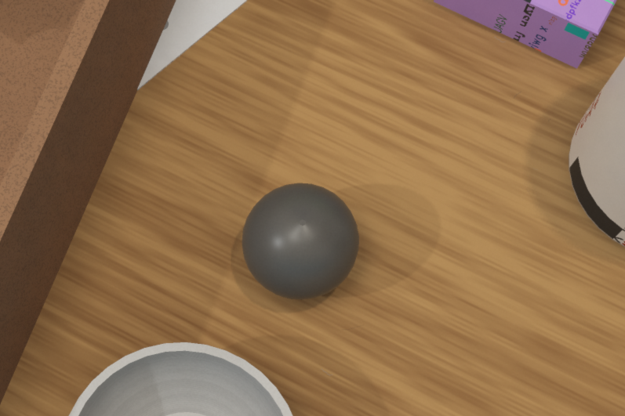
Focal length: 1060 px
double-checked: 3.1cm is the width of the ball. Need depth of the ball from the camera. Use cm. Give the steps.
Real size ≈ 3.1 cm (as stated)
Edge pixels: (259, 200), (341, 282)
Size in the image = √((341 - 259)² + (282 - 200)²) = 116 px
Distance = focal length · real size / size in the image = 1060 · 3.1 / 116 = 28.3 cm
